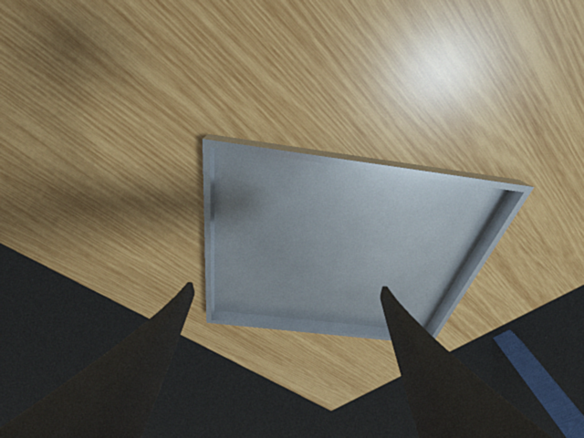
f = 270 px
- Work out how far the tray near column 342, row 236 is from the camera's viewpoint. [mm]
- Around 264 millimeters.
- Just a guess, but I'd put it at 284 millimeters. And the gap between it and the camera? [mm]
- Around 264 millimeters.
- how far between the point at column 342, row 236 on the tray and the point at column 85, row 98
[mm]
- Around 243 millimeters.
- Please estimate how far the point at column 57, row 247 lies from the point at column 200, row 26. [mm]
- Around 259 millimeters.
